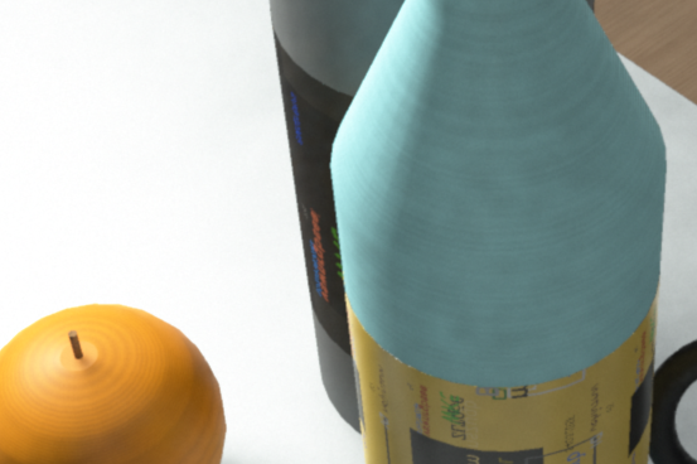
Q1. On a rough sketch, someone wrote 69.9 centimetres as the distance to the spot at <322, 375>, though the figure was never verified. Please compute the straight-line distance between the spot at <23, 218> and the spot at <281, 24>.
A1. 21.7 centimetres.

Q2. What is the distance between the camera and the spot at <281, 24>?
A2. 50.4 centimetres.

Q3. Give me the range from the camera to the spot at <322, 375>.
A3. 62.6 centimetres.

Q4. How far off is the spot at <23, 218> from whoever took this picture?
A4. 69.1 centimetres.

